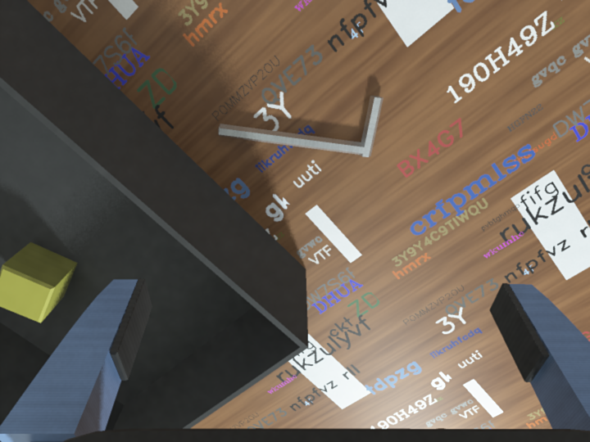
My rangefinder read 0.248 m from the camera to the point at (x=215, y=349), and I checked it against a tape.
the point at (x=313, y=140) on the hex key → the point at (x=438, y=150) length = 0.065 m
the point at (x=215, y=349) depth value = 0.248 m
